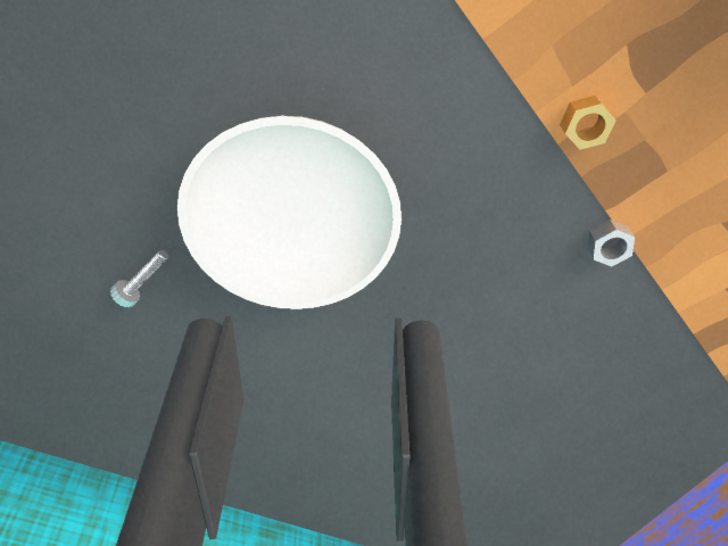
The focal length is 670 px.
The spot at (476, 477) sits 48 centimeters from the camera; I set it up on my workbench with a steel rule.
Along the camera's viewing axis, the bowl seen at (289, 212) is 34.4 centimeters out.
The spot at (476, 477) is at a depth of 48 centimeters.
